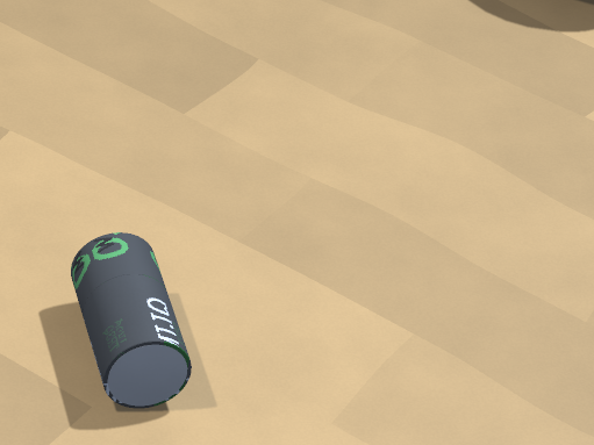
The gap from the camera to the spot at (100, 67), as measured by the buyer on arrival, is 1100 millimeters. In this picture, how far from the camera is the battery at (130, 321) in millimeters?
Roughly 921 millimeters
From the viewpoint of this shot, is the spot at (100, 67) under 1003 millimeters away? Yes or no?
No
